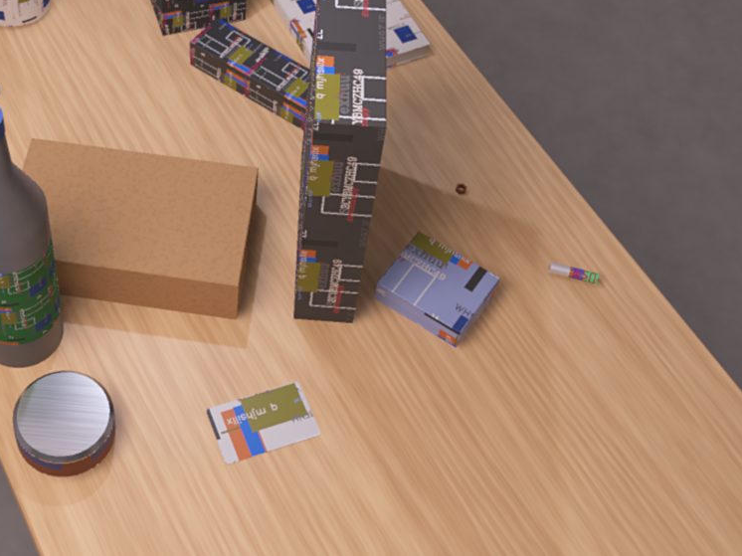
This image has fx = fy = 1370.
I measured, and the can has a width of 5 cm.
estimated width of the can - 5 cm.
